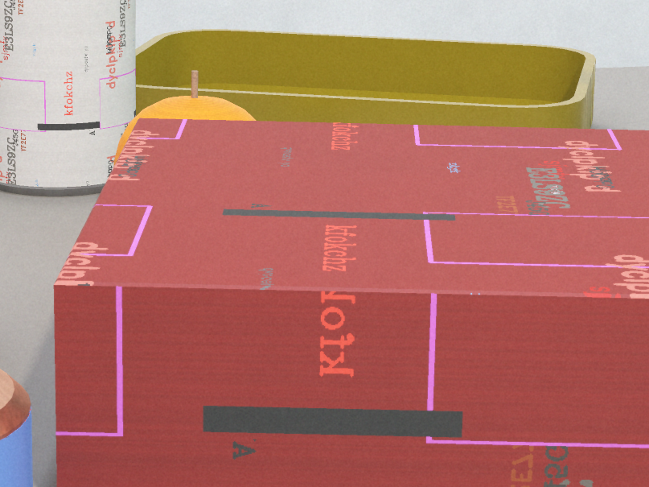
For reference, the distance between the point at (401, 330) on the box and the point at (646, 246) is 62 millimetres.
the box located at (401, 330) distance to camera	400 millimetres.
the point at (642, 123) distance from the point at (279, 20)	214 millimetres.
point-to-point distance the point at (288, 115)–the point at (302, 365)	309 millimetres.
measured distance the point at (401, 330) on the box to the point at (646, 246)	62 millimetres.
